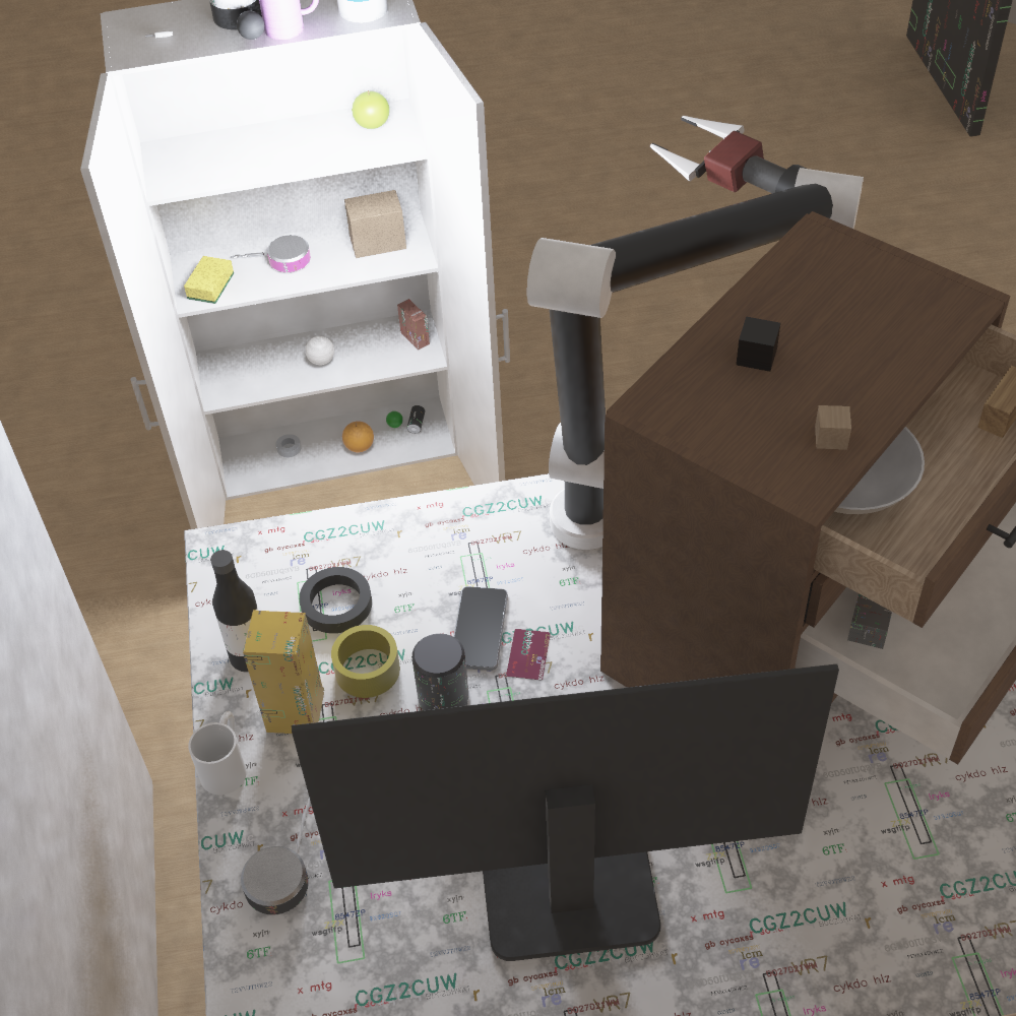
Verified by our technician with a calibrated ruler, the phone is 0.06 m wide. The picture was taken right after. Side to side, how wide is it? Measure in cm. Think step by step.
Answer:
True span ≈ 6.0 cm (from the question)
No estimate is needed, so the answer is 6.0 cm.
